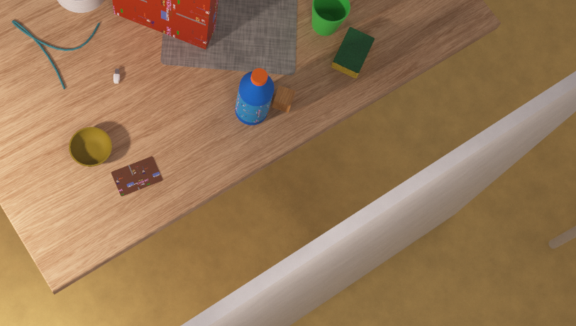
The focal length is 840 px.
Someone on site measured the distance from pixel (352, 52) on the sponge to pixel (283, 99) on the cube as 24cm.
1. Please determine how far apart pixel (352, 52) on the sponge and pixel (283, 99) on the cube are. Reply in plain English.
It's 24cm.
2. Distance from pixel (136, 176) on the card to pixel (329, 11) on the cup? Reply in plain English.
Straight line: 70cm.
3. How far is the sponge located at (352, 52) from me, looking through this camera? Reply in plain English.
The camera is 225cm from the sponge located at (352, 52).
